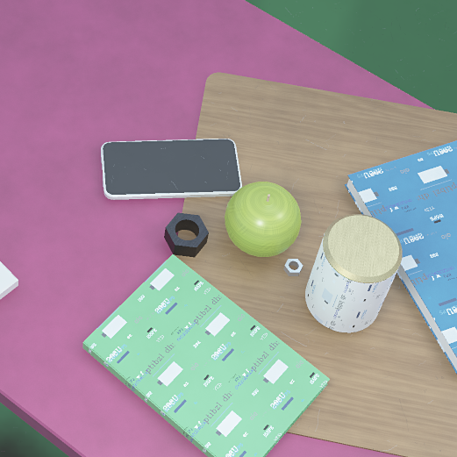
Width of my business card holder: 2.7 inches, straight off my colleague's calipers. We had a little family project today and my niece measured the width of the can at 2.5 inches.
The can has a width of 2.5 inches.
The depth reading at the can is 40.4 inches.
